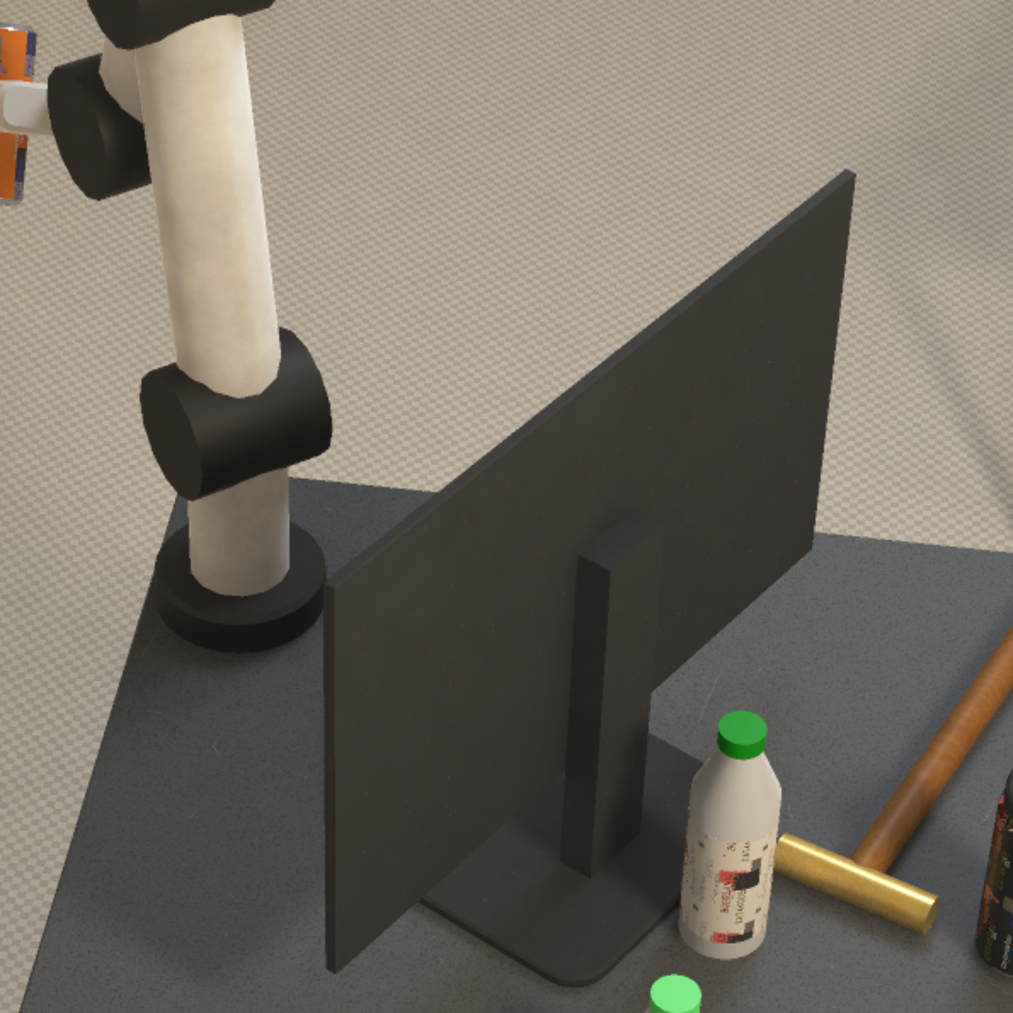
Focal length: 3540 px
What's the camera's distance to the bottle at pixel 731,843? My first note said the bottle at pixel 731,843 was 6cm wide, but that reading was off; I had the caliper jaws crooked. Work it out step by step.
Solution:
True span ≈ 5.4 cm
Opposite edges: (688, 830), (774, 839)
Apparent span = √((774 − 688)² + (839 − 830)²) = 86 px
Depth = focal length × true span ÷ apparent span = 3540 × 5.4 ÷ 86 = 222.3 cm
